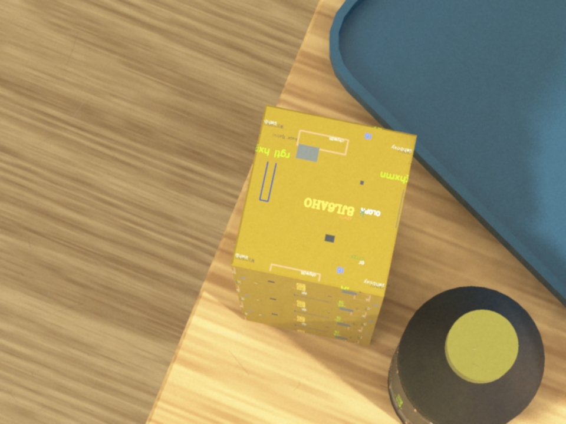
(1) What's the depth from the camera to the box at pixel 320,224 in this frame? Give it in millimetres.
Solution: The camera is separated from the box at pixel 320,224 by 859 mm.
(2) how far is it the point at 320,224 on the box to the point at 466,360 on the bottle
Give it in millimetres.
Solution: The distance from the point at 320,224 on the box to the point at 466,360 on the bottle is 84 mm.
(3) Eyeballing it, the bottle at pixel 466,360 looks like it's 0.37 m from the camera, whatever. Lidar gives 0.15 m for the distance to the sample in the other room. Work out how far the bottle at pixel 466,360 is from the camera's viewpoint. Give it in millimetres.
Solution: The depth of the bottle at pixel 466,360 is 864 mm.
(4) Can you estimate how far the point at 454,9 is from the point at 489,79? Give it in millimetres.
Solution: In the real scene, the point at 489,79 and the point at 454,9 are separated by 41 mm, point to point.
